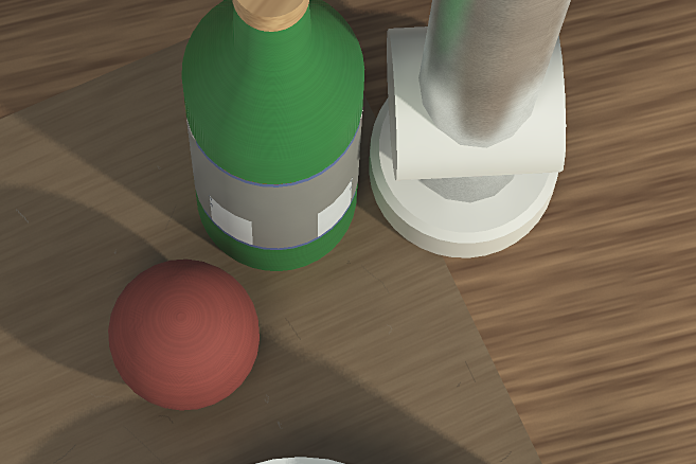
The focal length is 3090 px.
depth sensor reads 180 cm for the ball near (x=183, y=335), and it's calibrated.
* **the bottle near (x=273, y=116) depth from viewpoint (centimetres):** 164
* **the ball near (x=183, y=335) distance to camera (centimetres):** 180
